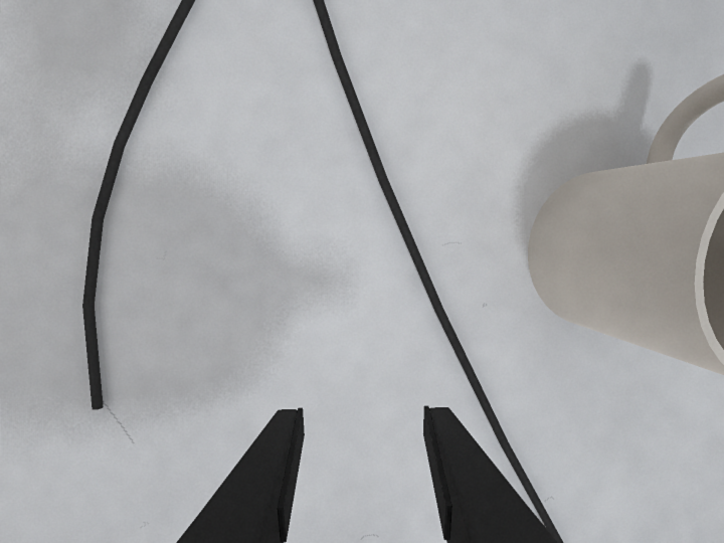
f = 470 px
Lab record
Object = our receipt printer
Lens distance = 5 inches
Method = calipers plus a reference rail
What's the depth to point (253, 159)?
About 7.9 inches.
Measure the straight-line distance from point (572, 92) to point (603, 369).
About 5.5 inches.
